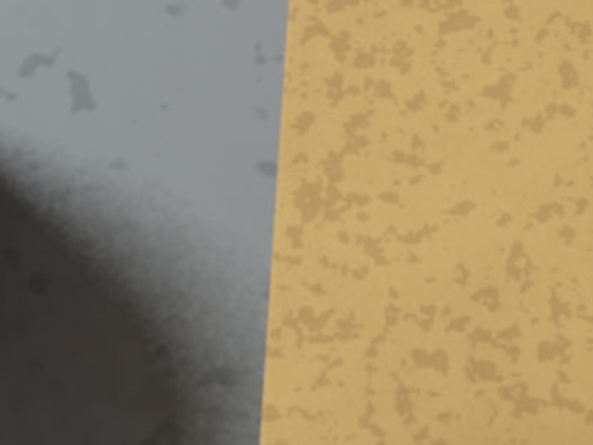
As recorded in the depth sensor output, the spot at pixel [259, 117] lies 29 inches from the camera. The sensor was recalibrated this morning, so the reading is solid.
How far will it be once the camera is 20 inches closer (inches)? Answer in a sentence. Going by the figure you gave, it's 9 inches.
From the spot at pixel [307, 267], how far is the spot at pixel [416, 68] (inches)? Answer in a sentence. I get 1.6 inches.
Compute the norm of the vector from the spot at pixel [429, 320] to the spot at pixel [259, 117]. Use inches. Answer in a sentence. It comes to 4.4 inches.
